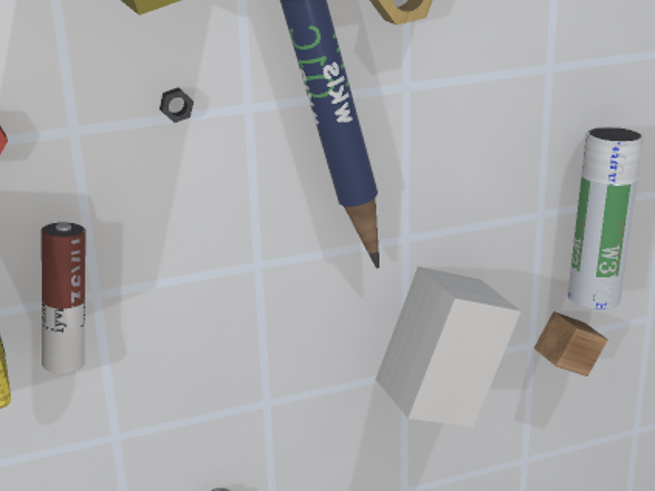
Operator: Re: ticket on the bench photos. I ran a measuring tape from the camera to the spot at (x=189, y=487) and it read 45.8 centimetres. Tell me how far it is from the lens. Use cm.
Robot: 45.8 centimetres
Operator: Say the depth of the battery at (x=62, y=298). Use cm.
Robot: about 38.1 centimetres
